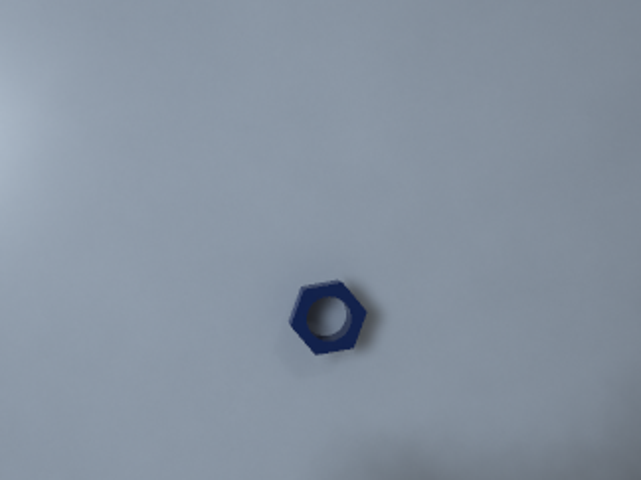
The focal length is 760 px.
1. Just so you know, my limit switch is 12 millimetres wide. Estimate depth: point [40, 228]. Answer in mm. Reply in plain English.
Relative to the camera, point [40, 228] sits at a depth of 215 millimetres.
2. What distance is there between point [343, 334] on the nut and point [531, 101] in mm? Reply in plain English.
Measured point to point, point [343, 334] on the nut and point [531, 101] are 88 millimetres apart.
